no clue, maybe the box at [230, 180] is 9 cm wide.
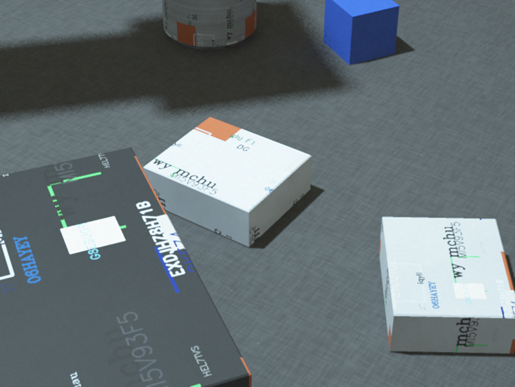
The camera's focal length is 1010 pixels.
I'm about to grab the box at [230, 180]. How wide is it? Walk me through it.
Depth ≈ 66.6 cm
Edges: (165, 150), (291, 206)
Size in pixels = √((291 − 165)² + (206 − 150)²) = 138 px
Real size = depth × size in pixels / focal length = 66.6 × 138 / 1010 = 9.1 cm
